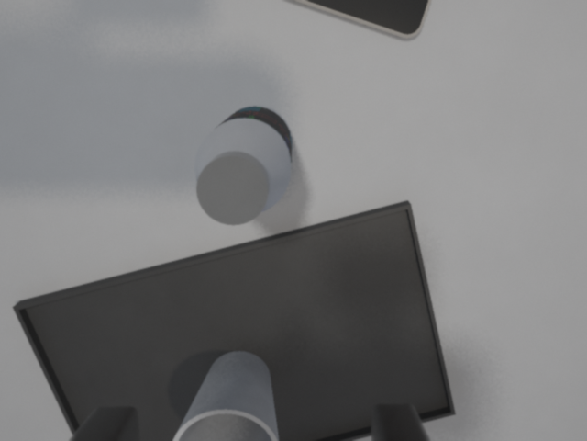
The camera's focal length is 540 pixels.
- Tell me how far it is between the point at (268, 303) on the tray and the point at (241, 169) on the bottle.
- 7.9 inches.
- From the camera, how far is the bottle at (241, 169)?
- 8.9 inches.
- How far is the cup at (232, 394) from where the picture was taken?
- 13.8 inches.
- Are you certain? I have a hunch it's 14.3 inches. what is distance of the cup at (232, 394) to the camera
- 13.8 inches.
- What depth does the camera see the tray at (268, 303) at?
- 16 inches.
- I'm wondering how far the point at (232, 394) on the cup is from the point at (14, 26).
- 10.8 inches.
